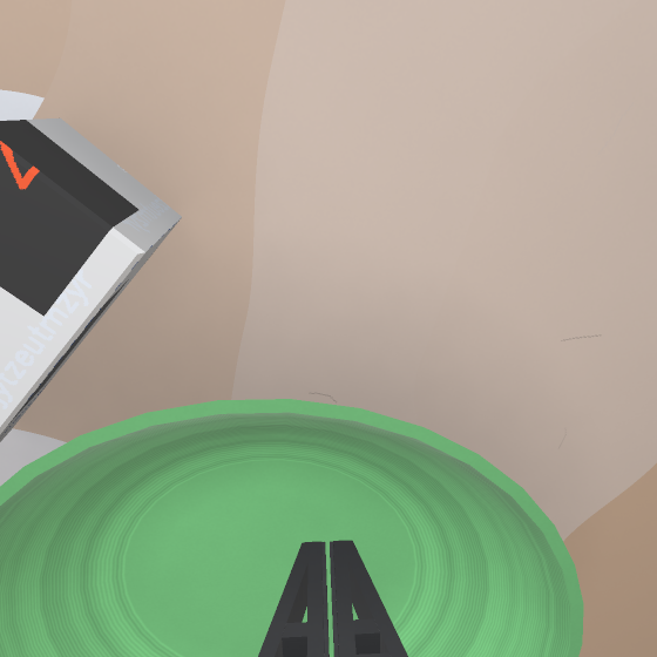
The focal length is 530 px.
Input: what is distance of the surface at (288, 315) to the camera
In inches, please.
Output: 5.1 inches.
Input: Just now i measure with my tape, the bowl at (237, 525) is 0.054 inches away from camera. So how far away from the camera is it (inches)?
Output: I think there's been a mix-up: it looks like 5.9 inches, not 0.054 inches.
